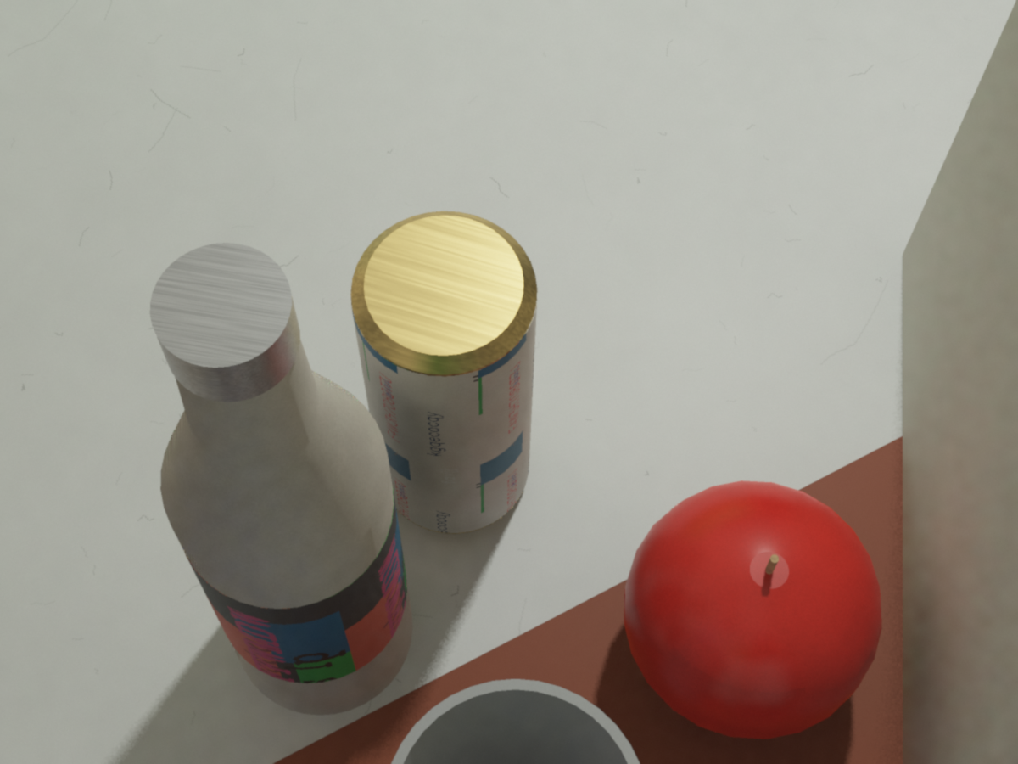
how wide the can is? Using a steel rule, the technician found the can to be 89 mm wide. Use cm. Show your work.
Physical span ≈ 8.9 cm (your figure)
Answer: 8.9 cm
